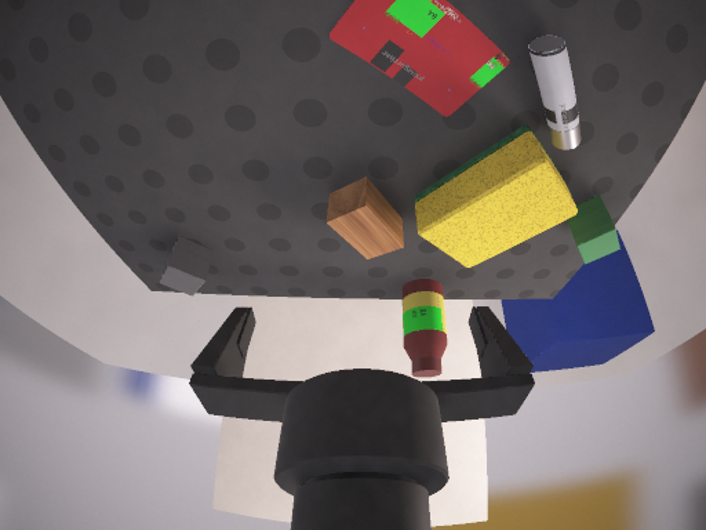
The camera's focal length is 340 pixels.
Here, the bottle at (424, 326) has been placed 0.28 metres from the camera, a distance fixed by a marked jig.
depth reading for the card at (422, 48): 0.133 metres
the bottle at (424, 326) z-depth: 0.28 metres
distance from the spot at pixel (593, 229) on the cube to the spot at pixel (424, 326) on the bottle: 0.157 metres
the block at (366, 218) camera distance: 0.201 metres
